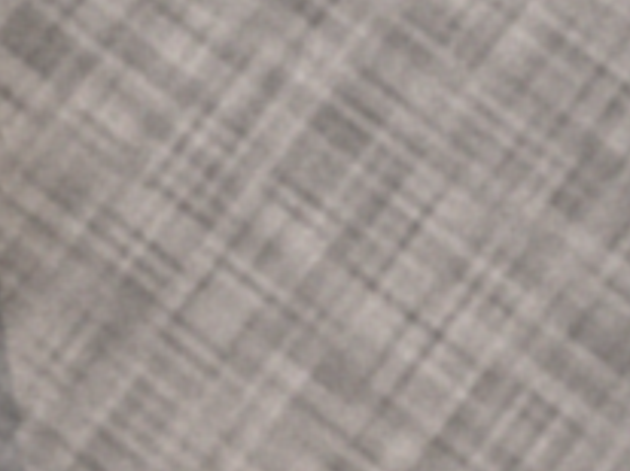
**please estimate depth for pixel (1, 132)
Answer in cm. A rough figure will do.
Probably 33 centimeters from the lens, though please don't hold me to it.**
Around 29 centimeters

